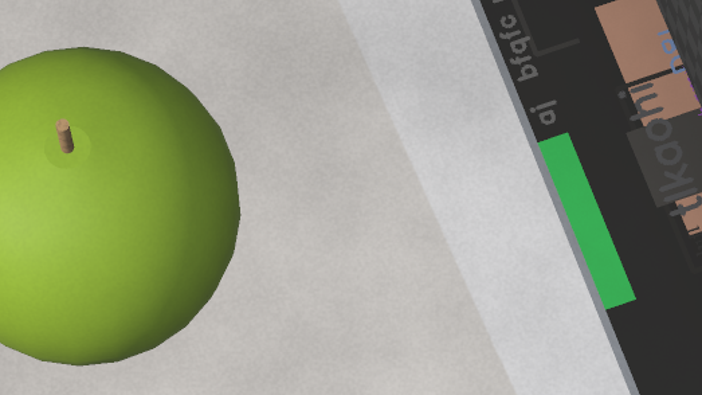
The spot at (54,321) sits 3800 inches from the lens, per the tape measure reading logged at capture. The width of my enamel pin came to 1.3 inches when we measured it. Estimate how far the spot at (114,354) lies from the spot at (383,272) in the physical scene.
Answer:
about 2.5 inches
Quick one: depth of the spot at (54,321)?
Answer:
That 3800 inches doesn't fit this picture. I'd estimate 31.6 inches.
